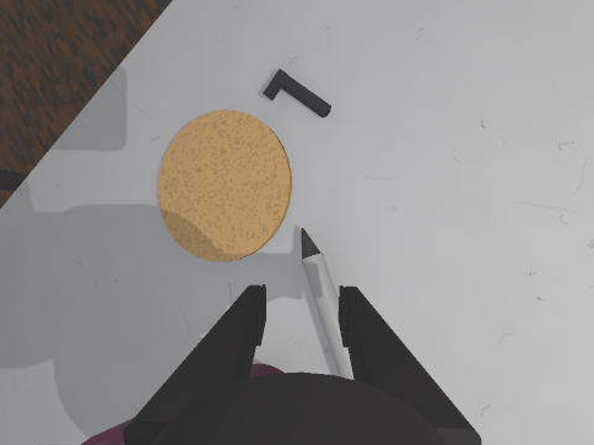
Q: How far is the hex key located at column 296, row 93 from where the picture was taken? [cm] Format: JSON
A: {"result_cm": 20.2}
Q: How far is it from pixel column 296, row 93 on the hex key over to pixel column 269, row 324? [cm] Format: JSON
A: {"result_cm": 13.8}
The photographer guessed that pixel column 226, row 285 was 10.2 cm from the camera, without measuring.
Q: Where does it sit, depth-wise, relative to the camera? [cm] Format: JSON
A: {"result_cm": 22.2}
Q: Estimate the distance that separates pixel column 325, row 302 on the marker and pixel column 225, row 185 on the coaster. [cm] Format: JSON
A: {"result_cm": 9.6}
